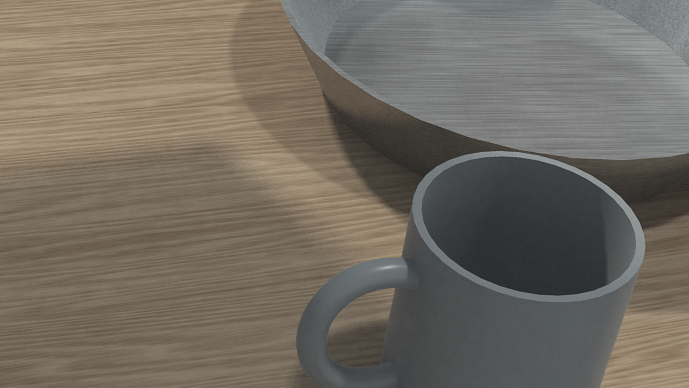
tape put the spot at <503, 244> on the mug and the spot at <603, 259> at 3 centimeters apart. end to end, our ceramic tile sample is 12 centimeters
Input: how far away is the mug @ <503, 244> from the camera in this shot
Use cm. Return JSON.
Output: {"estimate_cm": 38.7}
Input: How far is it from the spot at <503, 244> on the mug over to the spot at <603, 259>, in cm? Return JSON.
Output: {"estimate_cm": 3}
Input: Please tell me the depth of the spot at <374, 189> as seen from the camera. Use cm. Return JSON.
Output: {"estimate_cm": 45.4}
